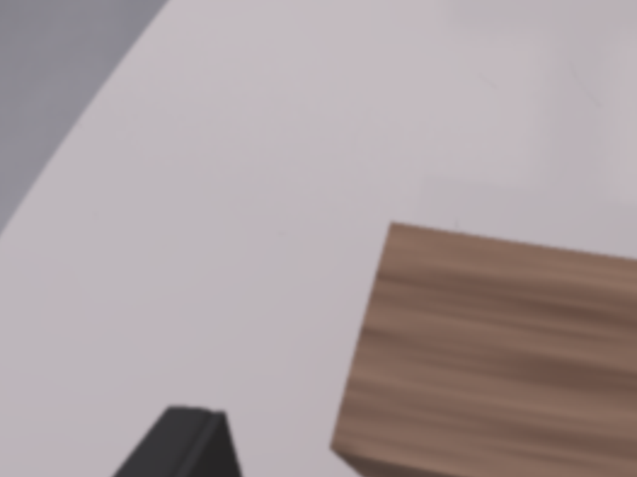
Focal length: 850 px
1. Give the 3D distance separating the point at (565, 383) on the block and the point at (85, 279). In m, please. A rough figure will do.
around 0.12 m
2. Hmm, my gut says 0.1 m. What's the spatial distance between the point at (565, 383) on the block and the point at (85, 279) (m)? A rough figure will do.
around 0.12 m
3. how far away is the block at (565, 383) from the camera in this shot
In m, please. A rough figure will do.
around 0.14 m
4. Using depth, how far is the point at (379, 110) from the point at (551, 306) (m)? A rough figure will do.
around 0.08 m
